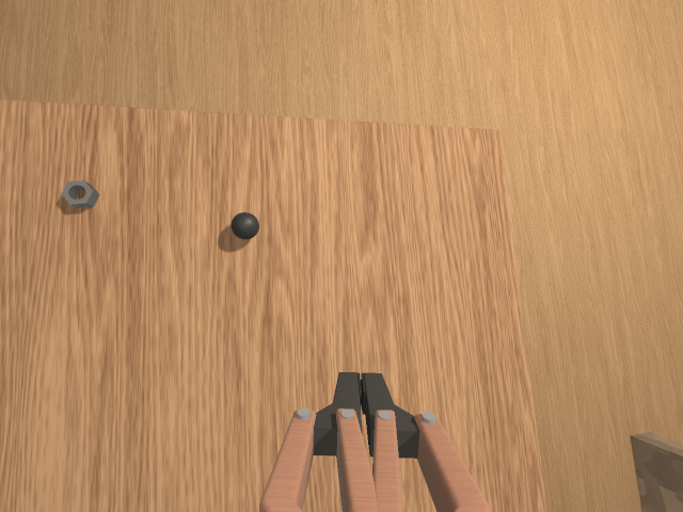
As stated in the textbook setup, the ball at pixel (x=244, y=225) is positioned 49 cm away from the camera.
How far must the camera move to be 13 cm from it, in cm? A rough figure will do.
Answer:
36 cm
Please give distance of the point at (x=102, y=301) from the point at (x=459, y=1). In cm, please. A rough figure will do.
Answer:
Approx. 206 cm
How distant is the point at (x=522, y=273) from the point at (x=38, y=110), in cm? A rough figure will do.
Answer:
Approx. 170 cm
